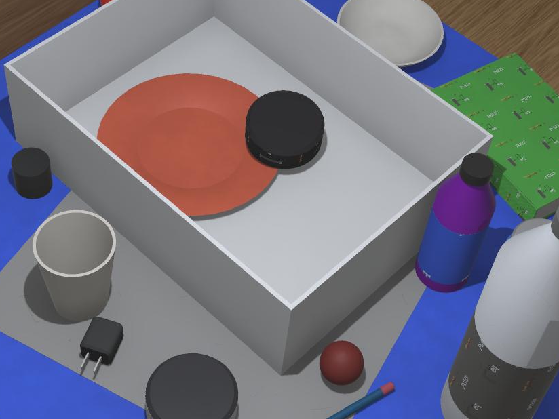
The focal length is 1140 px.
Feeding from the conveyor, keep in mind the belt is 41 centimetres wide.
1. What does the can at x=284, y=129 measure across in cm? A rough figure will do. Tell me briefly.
Approximately 8 centimetres.
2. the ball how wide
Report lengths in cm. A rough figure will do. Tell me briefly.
Roughly 4 centimetres.
